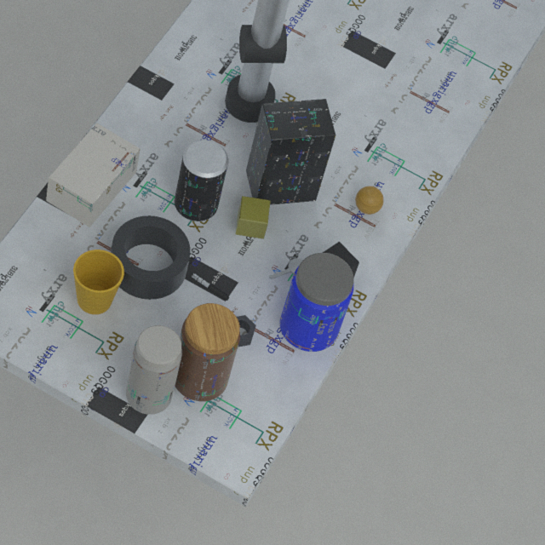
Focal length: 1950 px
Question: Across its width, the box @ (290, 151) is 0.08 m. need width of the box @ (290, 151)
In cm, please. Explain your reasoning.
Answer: Real size ≈ 8.0 cm (your figure)
So the width is 8.0 cm.
